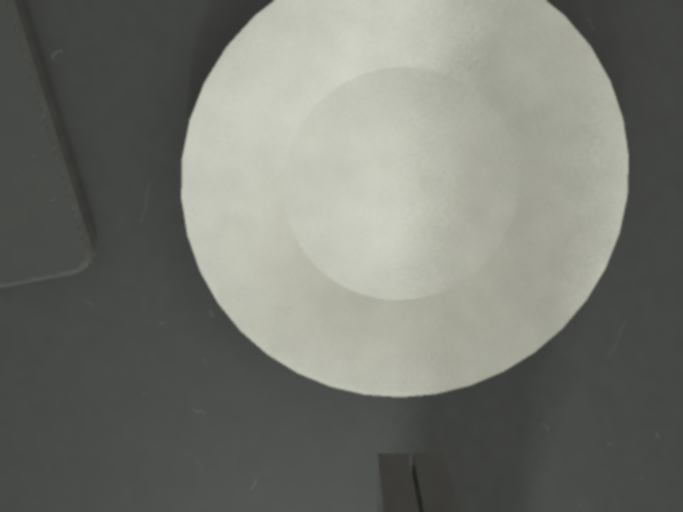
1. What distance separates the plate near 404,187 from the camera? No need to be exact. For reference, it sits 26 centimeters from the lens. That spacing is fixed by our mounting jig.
Using the given value, 26 centimeters.
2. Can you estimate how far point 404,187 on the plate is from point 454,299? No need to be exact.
It comes to 5 centimeters.
